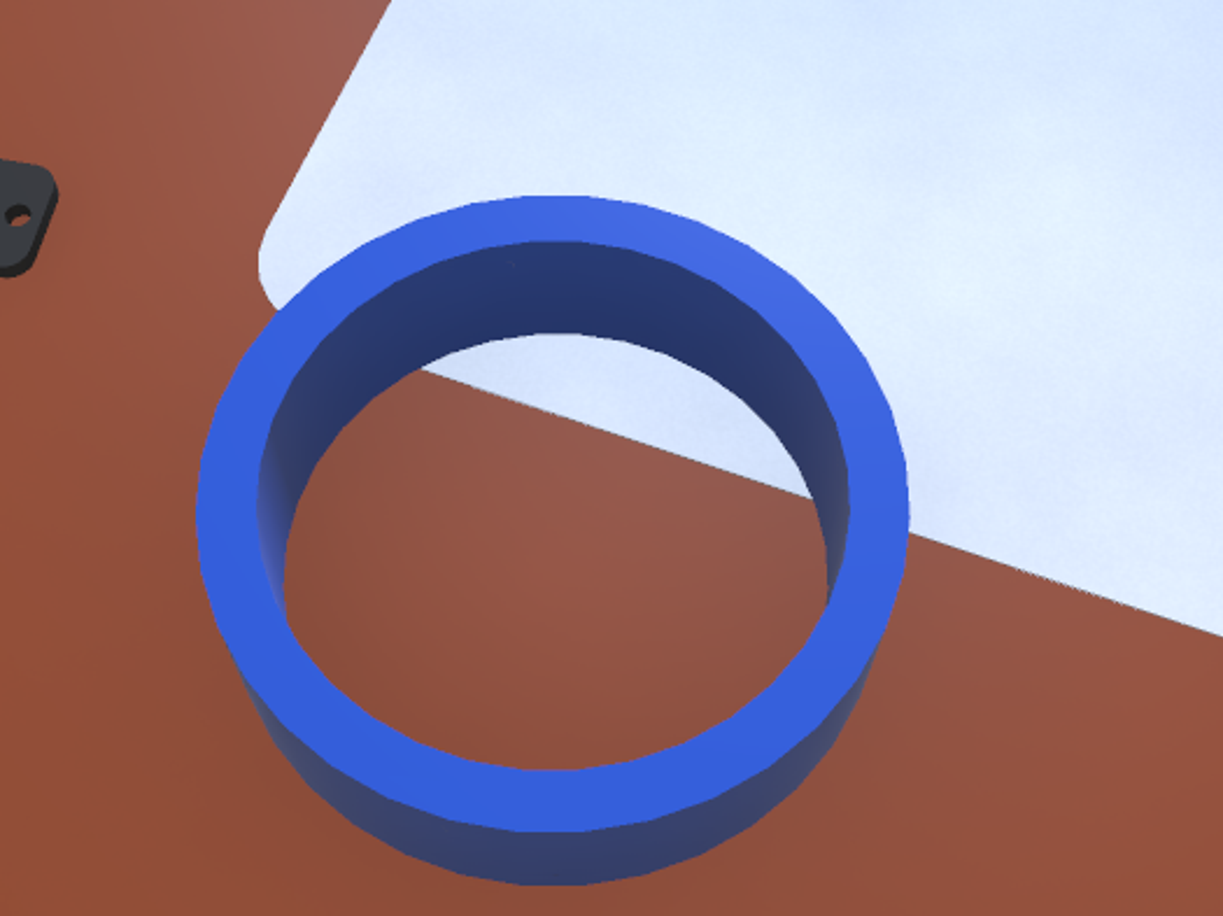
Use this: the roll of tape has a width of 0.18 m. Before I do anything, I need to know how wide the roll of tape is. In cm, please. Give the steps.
Physical span = 18.0 cm, as given
There's nothing to calculate: the width is 18.0 cm.
